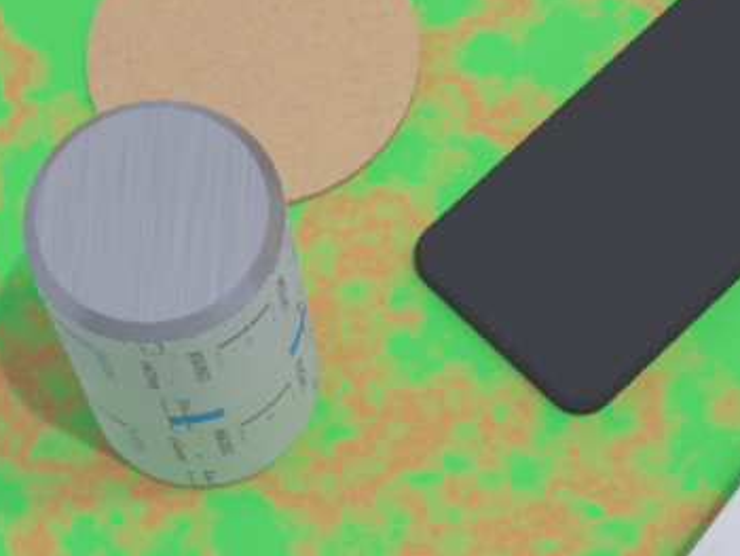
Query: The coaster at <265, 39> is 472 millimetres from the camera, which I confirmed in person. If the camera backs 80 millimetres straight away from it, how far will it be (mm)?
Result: 552
